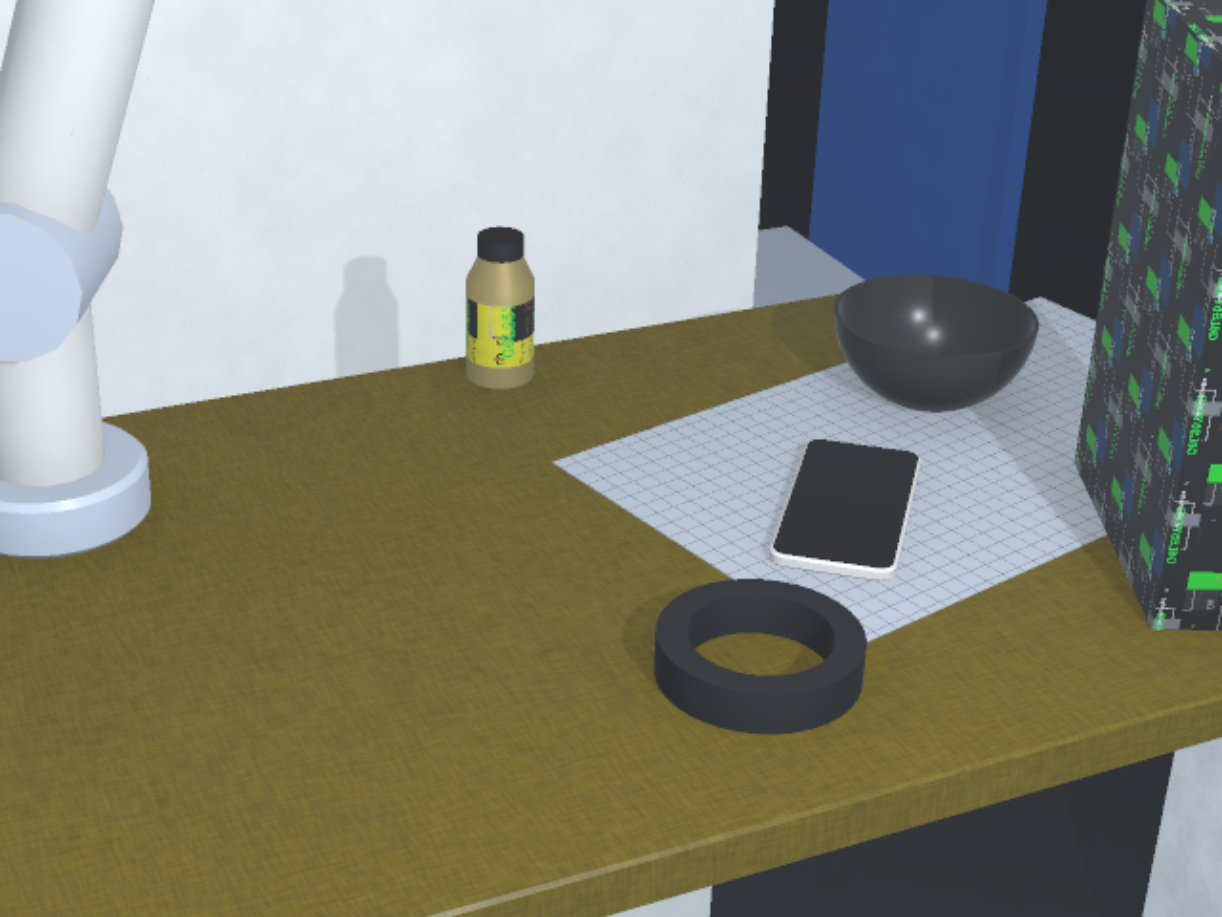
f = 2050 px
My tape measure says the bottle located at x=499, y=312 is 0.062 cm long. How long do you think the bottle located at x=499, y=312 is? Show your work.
0.062 cm can't be right, so I'll go by the picture.
Distance from the camera ≈ 133.1 cm
Edge pixels: (500, 228), (500, 386)
Apparent size = 386 − 228 = 158 px
Real size = distance from the camera × apparent size / focal length = 133.1 × 158 / 2050 = 10.3 cm
